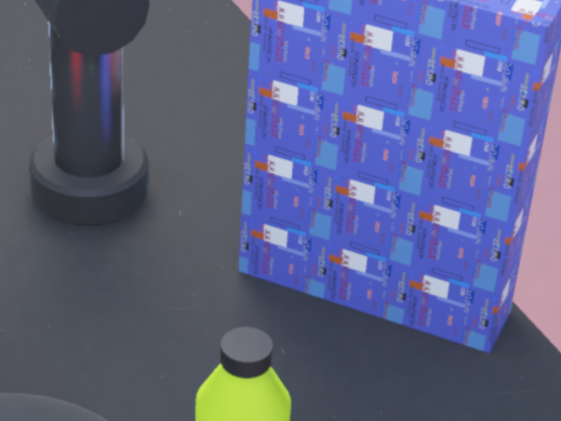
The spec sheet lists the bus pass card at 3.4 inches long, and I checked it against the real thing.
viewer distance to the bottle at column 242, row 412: 35.9 inches
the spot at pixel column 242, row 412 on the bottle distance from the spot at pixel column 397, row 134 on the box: 9.8 inches
